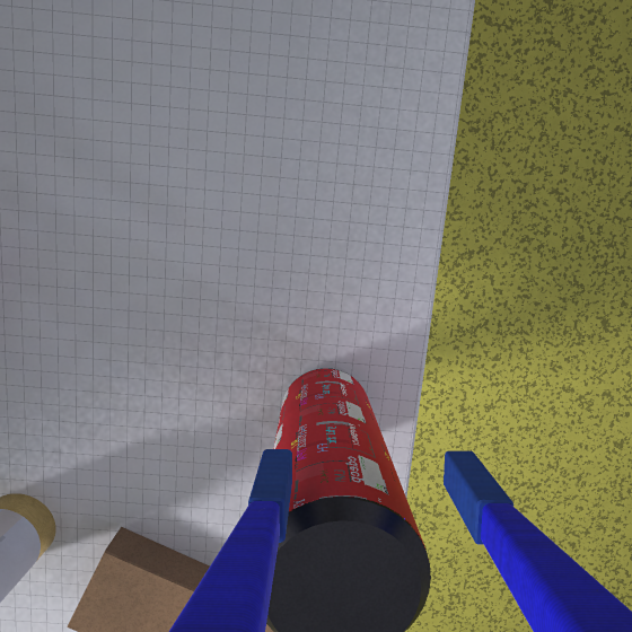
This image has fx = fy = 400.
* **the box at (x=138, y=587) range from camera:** 24 cm.
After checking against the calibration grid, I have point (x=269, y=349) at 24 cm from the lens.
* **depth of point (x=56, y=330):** 23.6 cm.
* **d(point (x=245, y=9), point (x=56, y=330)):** 20.6 cm.
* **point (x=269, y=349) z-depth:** 24 cm.
